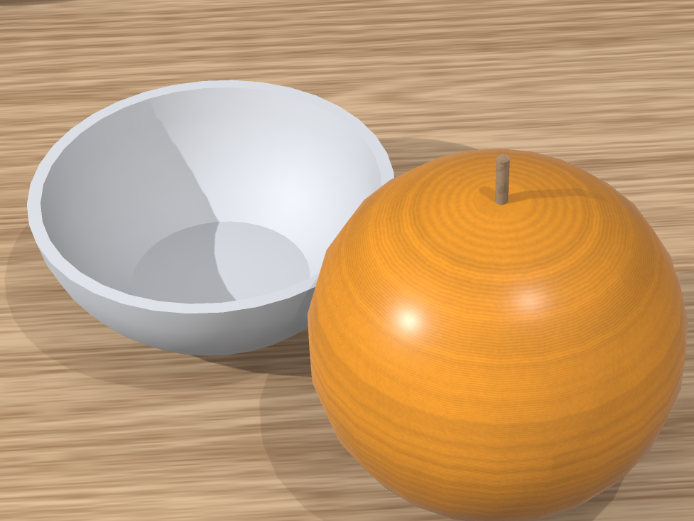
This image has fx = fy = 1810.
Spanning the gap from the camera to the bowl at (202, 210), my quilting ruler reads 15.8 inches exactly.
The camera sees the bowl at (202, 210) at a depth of 15.8 inches.
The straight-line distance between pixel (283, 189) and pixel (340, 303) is 3.5 inches.
